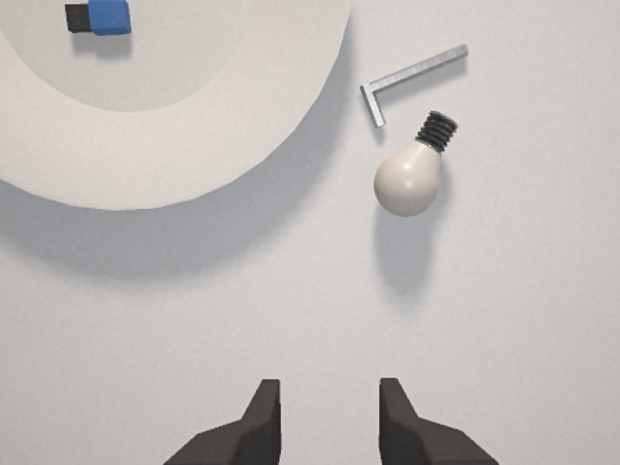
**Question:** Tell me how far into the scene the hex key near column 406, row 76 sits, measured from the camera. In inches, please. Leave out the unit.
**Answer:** 10

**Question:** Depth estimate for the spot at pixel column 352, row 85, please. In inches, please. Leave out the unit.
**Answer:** 10.3

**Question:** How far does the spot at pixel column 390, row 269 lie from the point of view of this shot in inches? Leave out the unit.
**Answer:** 10.7

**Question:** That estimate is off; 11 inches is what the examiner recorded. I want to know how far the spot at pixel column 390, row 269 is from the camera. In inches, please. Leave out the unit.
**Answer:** 11

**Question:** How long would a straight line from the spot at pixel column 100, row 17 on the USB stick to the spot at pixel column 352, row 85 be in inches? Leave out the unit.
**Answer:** 5.2

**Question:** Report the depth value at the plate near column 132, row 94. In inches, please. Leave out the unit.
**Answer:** 10.7

